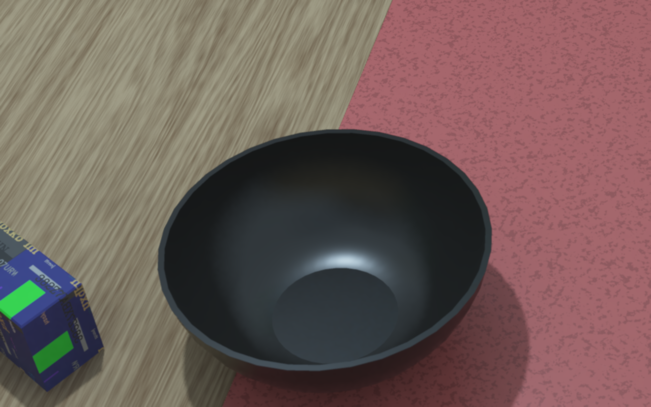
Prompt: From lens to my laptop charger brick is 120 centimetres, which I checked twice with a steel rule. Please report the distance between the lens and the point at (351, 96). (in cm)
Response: 77.7cm

